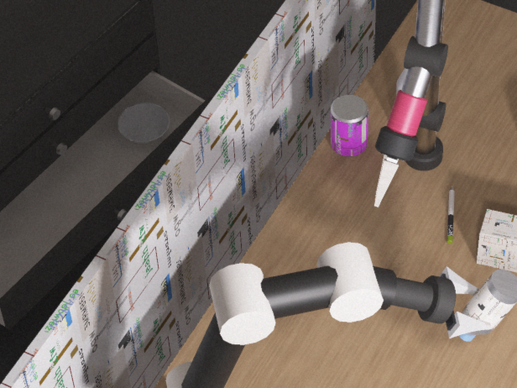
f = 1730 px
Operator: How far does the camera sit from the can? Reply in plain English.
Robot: It's roughly 3.38 metres from the lens.
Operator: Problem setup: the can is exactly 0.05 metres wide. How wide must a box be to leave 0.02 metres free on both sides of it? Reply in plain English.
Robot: It works out to 0.09 metres.
